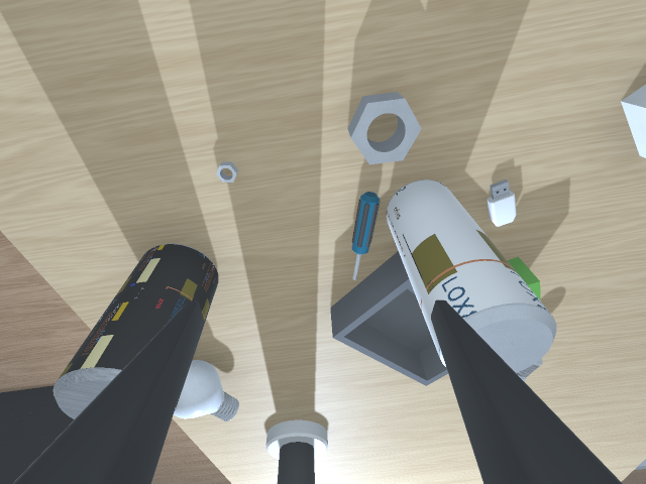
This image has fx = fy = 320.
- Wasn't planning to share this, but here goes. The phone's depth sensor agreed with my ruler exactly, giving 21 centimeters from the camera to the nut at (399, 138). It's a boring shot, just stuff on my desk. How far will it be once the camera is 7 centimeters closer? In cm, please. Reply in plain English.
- That would be 14 centimeters.
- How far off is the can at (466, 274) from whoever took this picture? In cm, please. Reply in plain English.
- The depth is 15.4 centimeters.
